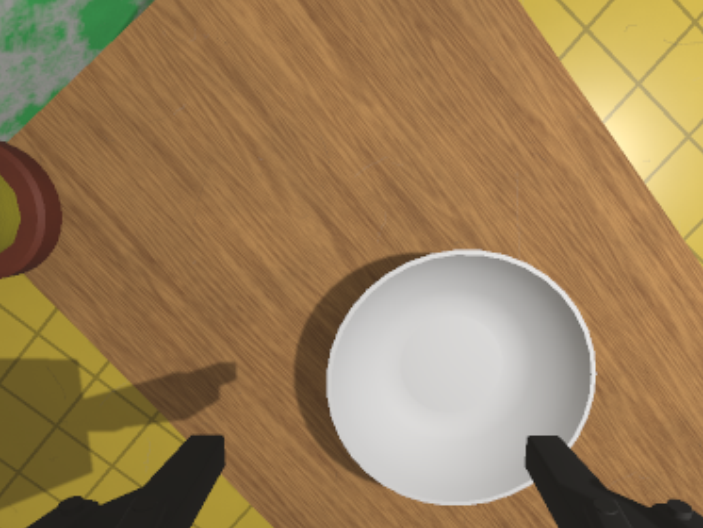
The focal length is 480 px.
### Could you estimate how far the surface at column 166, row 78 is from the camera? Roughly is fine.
13 inches, roughly.

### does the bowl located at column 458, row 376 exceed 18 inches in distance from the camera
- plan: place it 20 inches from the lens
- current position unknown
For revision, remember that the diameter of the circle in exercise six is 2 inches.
no

